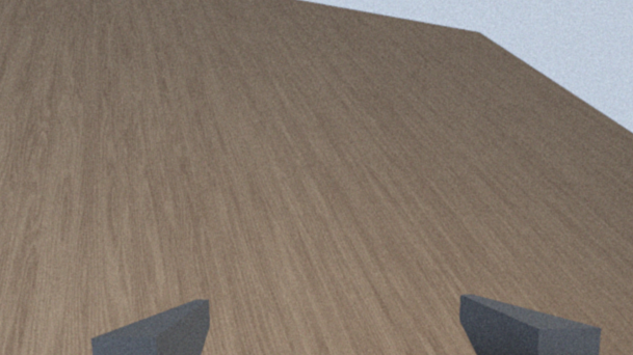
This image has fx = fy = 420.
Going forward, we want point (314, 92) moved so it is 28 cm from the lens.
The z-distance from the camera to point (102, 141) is 190 cm.
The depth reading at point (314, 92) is 290 cm.
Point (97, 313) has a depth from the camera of 128 cm.
